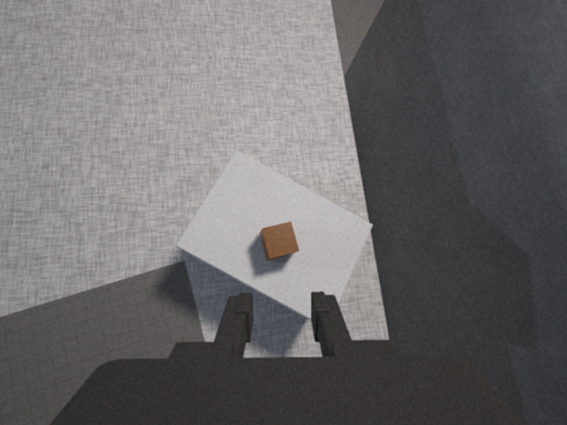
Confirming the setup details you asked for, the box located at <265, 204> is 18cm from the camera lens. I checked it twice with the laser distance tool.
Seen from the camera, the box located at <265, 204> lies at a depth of 18cm.
